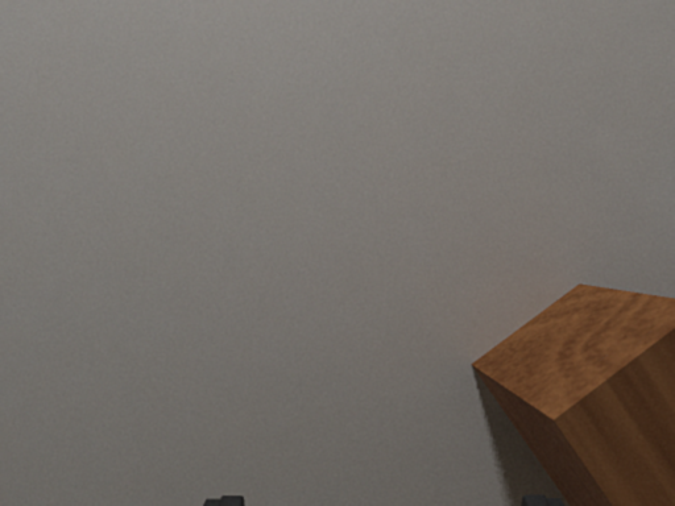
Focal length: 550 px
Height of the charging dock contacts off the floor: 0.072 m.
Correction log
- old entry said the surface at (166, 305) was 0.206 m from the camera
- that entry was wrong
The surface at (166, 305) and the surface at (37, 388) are 0.051 m apart.
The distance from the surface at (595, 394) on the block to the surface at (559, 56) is 0.125 m.
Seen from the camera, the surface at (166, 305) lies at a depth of 0.189 m.
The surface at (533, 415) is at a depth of 0.158 m.
